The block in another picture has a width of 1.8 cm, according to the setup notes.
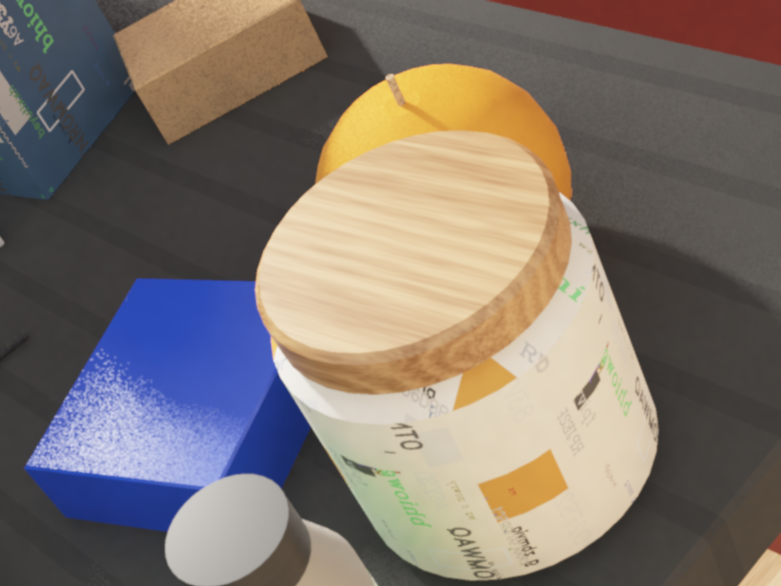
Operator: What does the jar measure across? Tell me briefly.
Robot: About 8.3 cm.
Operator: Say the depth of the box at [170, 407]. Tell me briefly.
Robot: The box at [170, 407] sits about 46.6 cm away.
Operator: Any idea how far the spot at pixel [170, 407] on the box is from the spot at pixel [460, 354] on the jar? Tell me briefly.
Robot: 14.2 cm or so.
